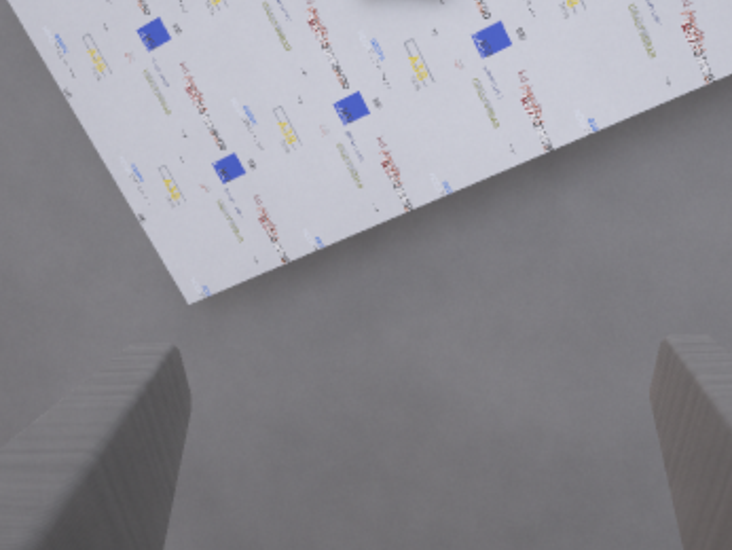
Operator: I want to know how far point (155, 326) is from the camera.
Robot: ~12.8 inches.
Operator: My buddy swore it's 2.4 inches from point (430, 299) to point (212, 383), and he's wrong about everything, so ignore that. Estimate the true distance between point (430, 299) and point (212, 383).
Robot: ~4.3 inches.
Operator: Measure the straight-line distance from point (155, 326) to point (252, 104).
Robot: ~5 inches.
